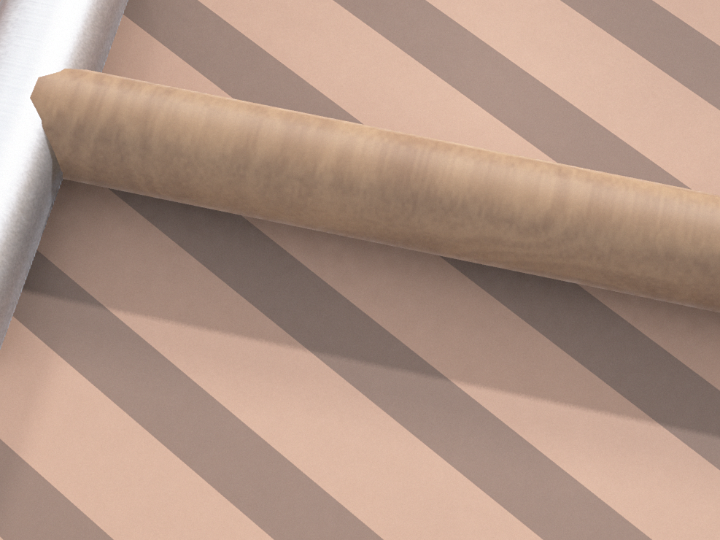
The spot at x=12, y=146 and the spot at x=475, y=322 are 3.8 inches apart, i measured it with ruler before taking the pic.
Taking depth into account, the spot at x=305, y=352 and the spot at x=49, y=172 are 2.4 inches apart.
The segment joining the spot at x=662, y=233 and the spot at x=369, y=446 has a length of 2.7 inches.
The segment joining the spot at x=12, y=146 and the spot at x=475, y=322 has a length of 3.8 inches.
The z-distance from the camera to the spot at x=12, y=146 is 13.3 inches.
